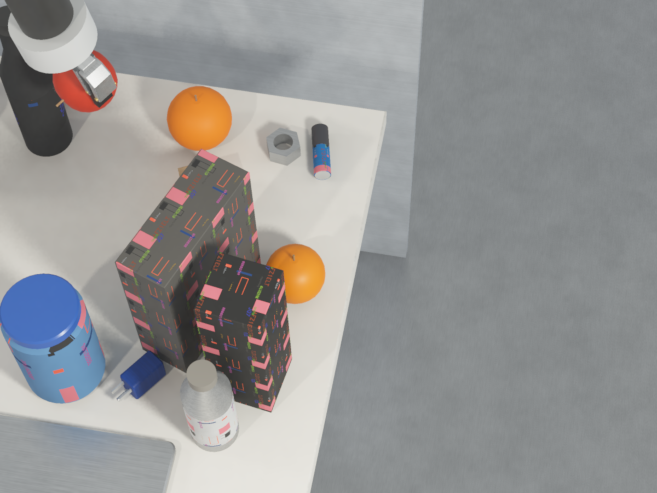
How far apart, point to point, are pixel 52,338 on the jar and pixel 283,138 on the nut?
0.43 m
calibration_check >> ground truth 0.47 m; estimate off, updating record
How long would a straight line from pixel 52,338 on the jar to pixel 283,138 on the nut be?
0.47 m
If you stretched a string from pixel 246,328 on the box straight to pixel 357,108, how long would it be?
0.51 m
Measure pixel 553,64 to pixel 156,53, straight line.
1.06 m
